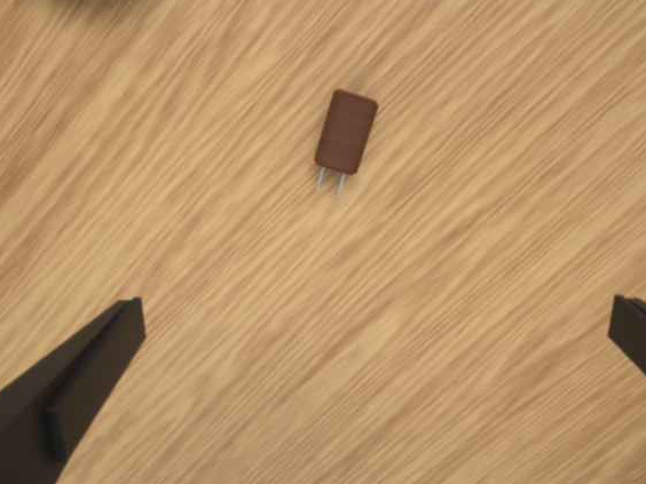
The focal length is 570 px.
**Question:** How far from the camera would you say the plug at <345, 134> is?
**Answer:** about 32.3 cm

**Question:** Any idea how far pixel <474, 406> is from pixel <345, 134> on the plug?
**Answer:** about 21.7 cm

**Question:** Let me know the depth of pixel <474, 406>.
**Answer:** about 40.4 cm

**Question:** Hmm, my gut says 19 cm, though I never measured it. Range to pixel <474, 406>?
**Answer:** about 40.4 cm

